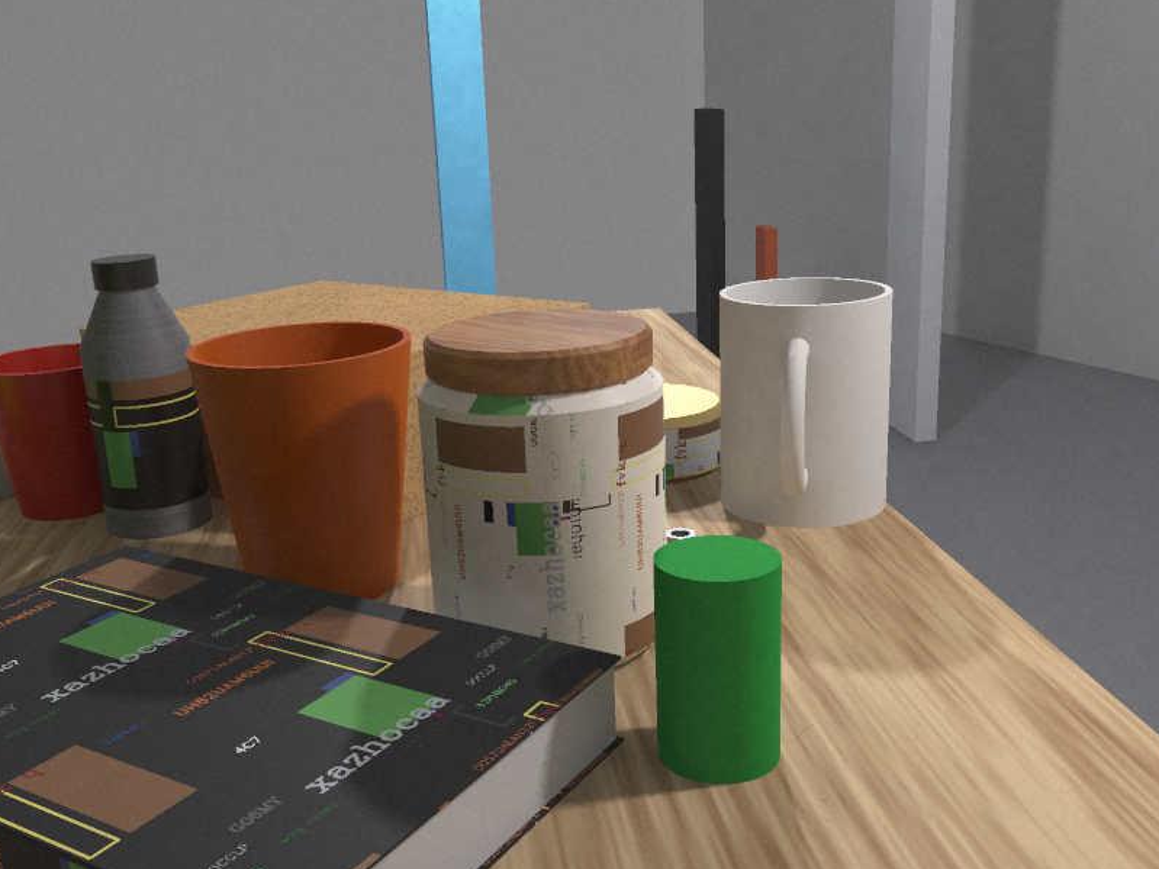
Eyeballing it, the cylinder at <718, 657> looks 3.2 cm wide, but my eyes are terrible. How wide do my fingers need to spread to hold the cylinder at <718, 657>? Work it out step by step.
Distance ≈ 36.8 cm
Edges: (656, 660), (779, 660)
Apparent size = 779 − 656 = 123 px
Focal length ≈ 1260 px
Physical size = distance × apparent size / focal length = 36.8 × 123 / 1260 = 3.6 cm
